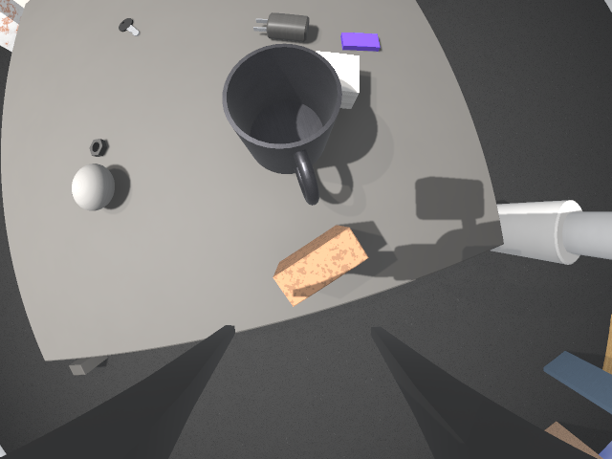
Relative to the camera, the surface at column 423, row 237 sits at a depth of 27.7 cm.
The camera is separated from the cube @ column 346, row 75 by 22.8 cm.
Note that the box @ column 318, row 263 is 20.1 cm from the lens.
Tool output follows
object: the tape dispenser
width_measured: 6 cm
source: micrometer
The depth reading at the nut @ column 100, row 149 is 25.3 cm.
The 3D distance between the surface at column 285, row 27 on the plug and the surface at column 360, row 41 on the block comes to 8.3 cm.
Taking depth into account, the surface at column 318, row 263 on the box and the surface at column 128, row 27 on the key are 38.6 cm apart.
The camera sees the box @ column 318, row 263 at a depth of 20.1 cm.
